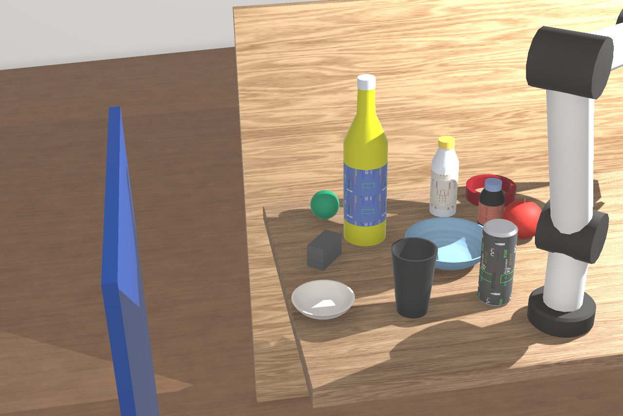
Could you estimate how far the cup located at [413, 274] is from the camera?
Roughly 55.3 inches

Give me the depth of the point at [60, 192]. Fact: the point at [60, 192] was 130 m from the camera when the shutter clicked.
That 130 m doesn't fit this picture. I'd estimate 134 inches.

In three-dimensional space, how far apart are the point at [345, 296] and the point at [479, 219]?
Roughly 13.2 inches

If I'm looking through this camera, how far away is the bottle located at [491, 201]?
Roughly 64.7 inches

